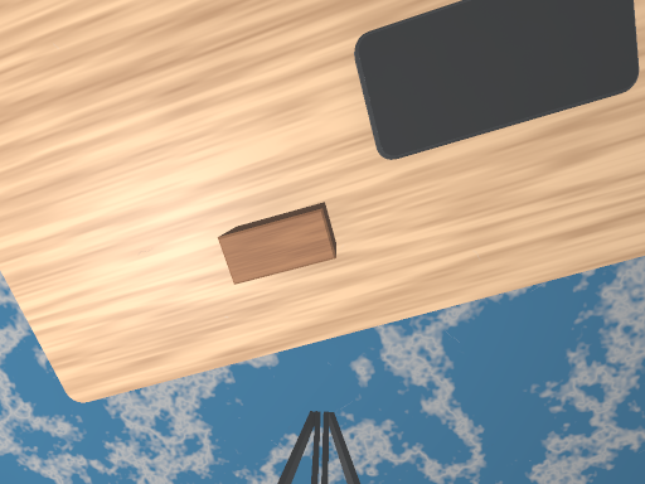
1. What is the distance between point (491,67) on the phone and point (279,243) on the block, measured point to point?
Approx. 14.8 cm
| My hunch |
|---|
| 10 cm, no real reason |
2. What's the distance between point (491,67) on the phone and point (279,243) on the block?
Approx. 14.8 cm
